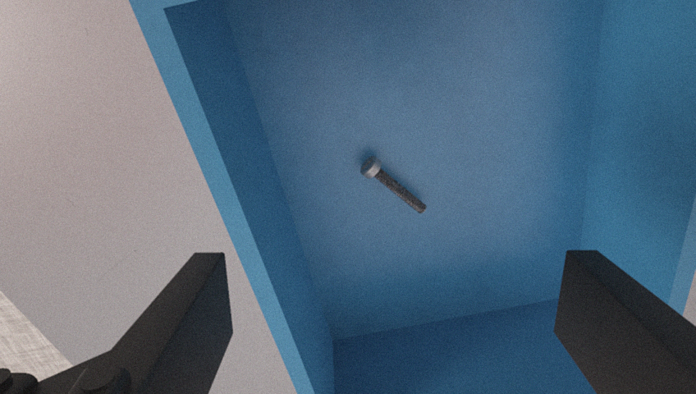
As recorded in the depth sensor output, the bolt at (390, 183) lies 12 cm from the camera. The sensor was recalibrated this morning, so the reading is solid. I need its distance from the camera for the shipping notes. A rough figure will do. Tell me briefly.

I'll go with the given 12 cm.

